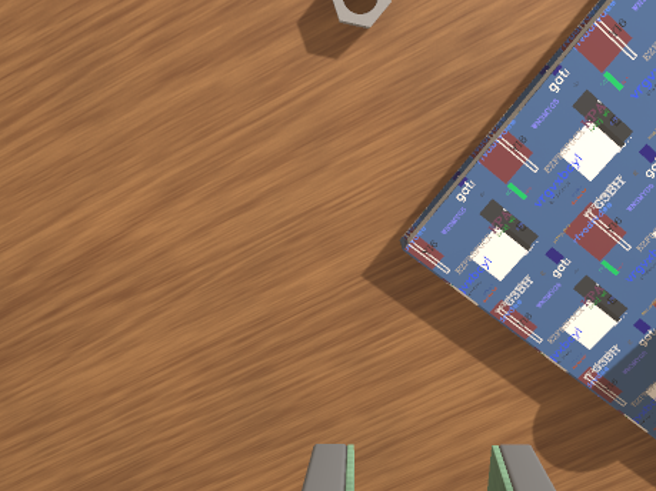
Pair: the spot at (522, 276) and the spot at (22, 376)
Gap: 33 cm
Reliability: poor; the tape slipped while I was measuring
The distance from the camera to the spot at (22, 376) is 25 cm.
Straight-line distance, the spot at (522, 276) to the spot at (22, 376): 22 cm.
